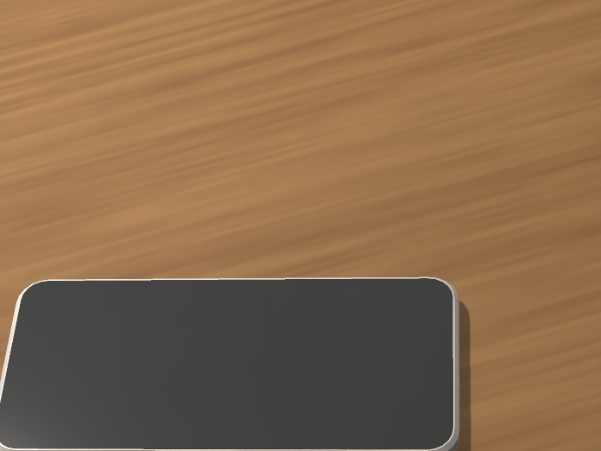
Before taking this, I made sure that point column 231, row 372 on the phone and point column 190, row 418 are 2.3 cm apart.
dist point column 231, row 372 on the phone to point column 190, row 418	2.3 cm
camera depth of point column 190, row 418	61.3 cm
